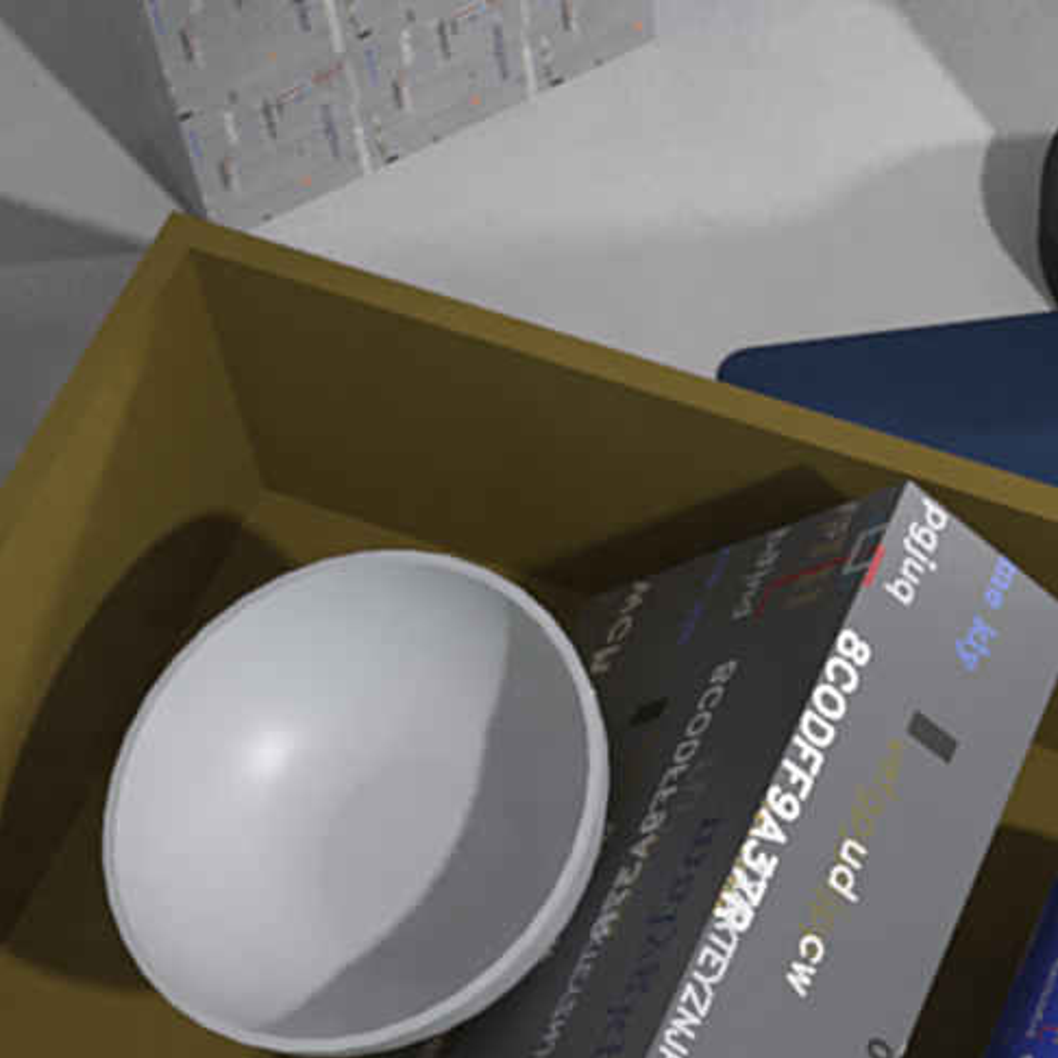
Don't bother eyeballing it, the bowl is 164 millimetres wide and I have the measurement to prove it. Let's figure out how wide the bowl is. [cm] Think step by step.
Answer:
Actual span ≈ 16.4 cm (from the question)
Answer: 16.4 cm
